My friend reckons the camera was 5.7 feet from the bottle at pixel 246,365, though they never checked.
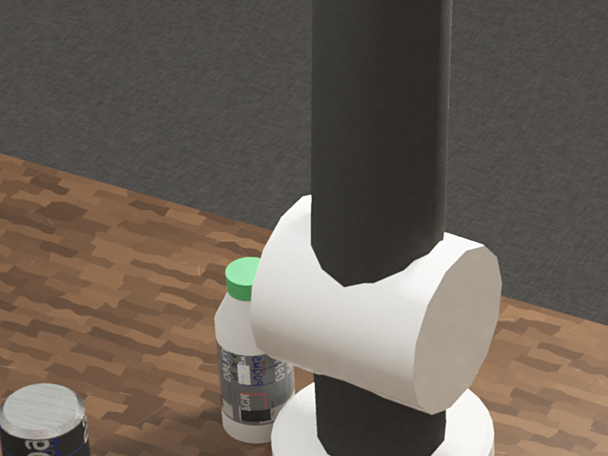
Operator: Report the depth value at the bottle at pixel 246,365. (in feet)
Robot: approximately 7.1 feet
